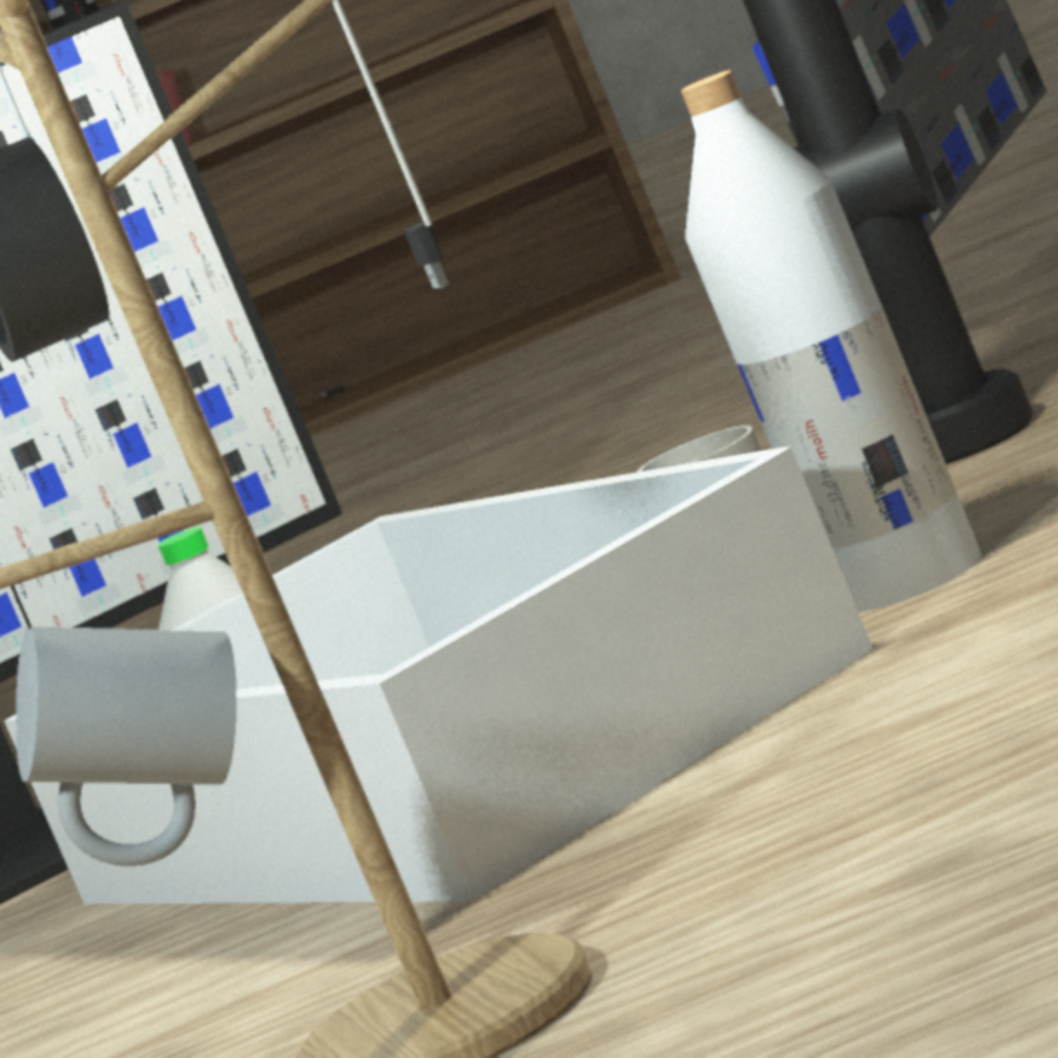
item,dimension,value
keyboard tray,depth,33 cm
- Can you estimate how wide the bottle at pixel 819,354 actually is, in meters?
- About 0.09 metres
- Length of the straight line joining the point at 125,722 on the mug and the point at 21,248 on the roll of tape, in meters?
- About 0.22 metres
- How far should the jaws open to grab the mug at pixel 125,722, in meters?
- About 0.09 metres
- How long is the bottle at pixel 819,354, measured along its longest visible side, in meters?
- About 0.31 metres
